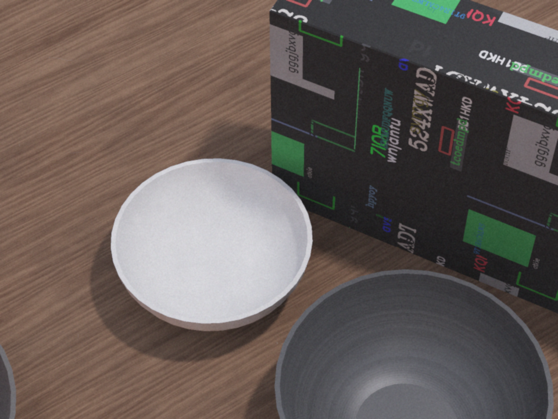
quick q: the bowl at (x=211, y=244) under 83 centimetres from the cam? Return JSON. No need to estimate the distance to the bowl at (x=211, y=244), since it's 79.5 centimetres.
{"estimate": true}
